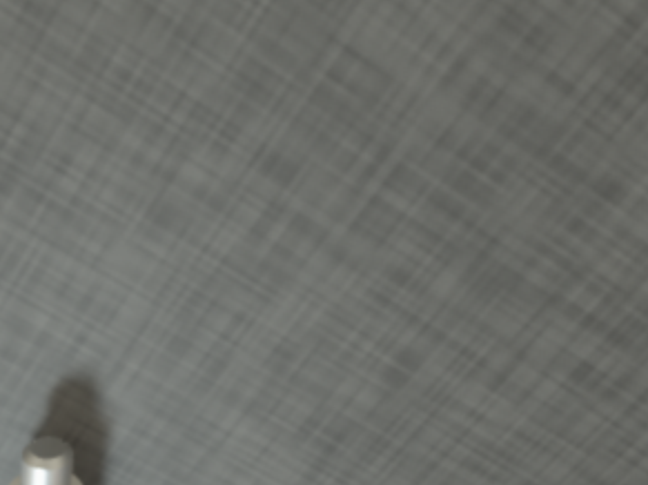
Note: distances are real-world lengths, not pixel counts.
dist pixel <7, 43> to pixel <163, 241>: 5cm
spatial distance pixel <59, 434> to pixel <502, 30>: 14cm
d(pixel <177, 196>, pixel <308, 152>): 3cm
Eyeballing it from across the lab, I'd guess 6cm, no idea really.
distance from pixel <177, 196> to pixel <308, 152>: 3cm
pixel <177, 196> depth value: 18cm
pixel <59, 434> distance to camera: 21cm
